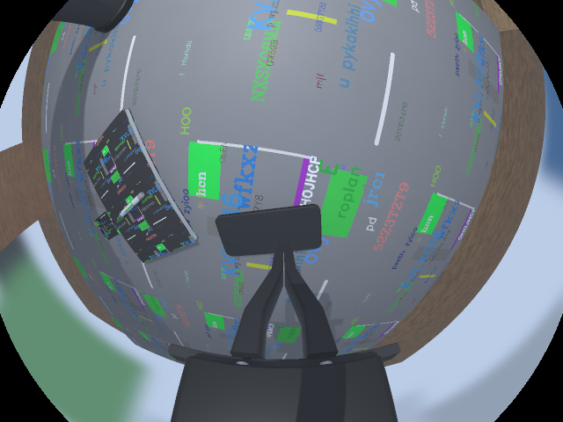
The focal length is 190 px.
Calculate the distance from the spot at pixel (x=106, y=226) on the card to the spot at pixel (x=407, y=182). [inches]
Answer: approximately 21.5 in
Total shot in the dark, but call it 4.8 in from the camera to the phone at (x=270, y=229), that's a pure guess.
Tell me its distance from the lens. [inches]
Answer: approximately 9.8 in
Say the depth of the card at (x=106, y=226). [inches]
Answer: approximately 10.4 in
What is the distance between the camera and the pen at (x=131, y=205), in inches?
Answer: approximately 8.6 in
